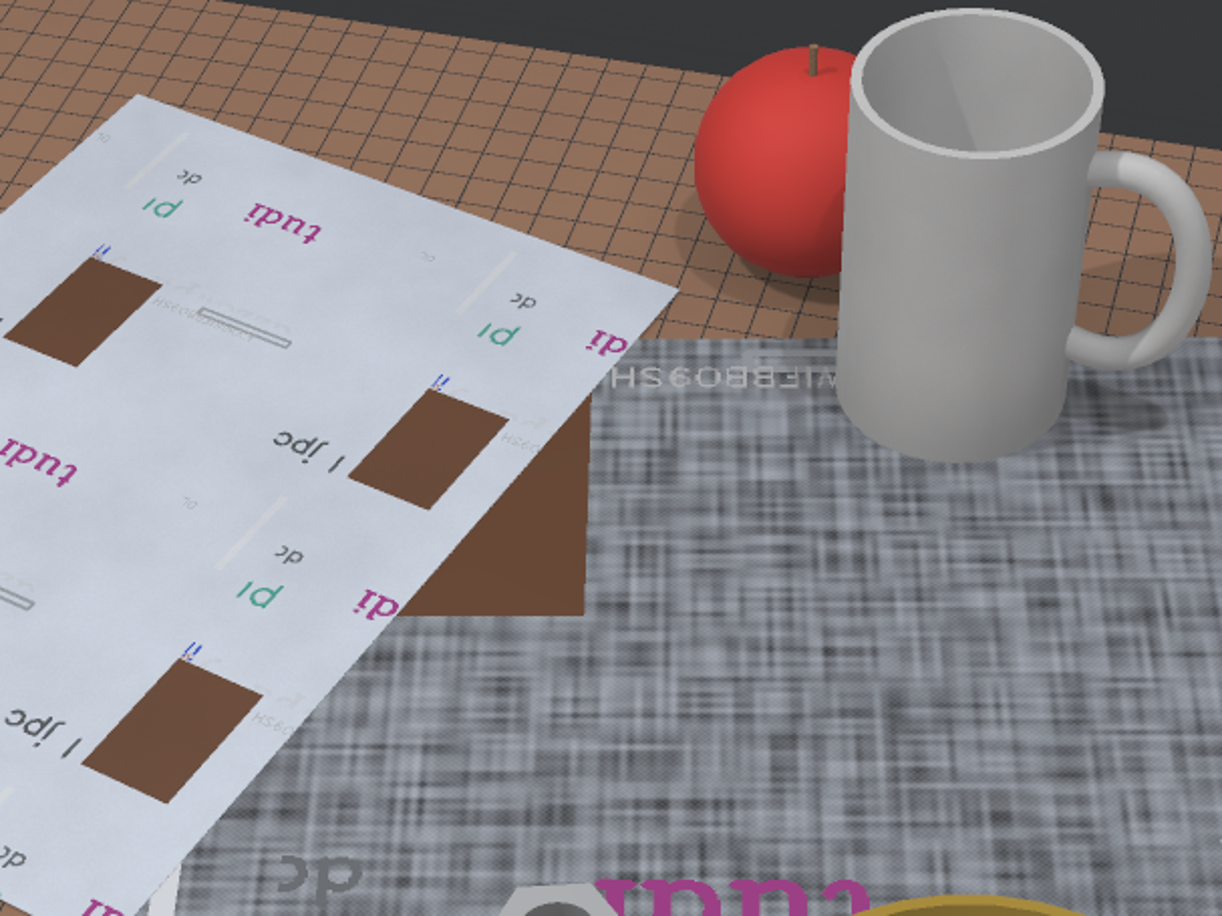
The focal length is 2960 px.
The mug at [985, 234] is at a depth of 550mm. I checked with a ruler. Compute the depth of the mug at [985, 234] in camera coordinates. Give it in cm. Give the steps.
Distance from the camera = 55.0 cm, as given
No estimate is needed, so the answer is 55.0 cm.
